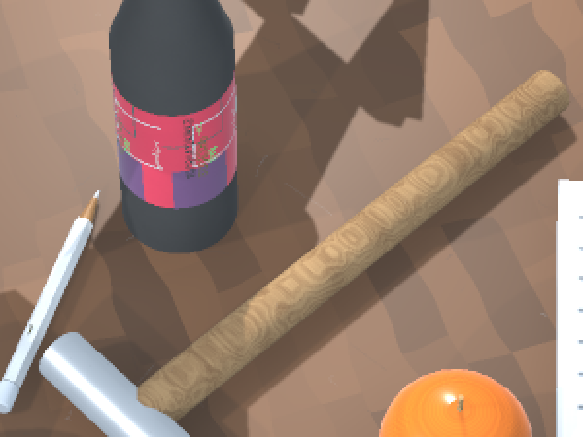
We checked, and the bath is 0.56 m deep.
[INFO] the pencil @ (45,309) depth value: 1.32 m
